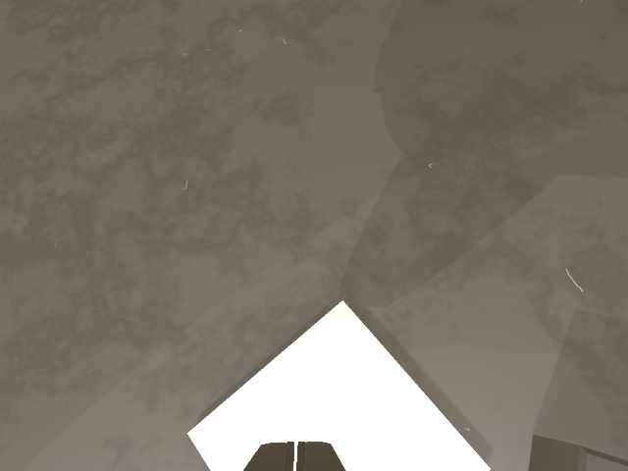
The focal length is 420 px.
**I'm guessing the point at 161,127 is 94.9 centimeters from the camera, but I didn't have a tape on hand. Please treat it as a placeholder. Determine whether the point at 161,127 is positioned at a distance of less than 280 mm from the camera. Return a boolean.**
true

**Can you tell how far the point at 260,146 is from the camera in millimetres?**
approx. 204 mm

